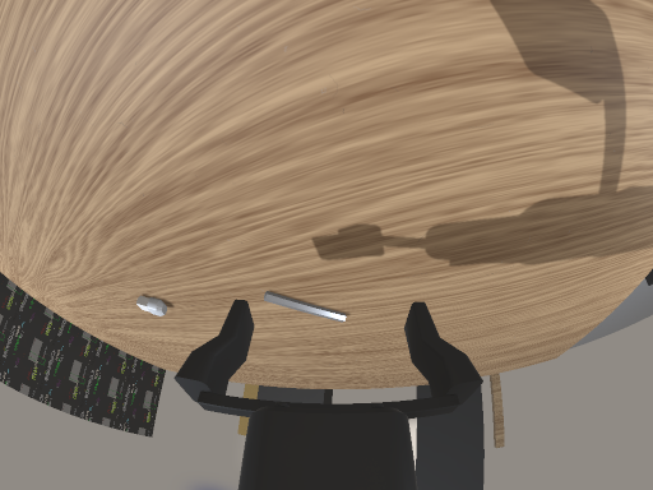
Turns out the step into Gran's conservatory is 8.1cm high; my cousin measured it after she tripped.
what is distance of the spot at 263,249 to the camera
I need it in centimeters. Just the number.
17.4
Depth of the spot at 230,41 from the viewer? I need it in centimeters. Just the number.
7.4
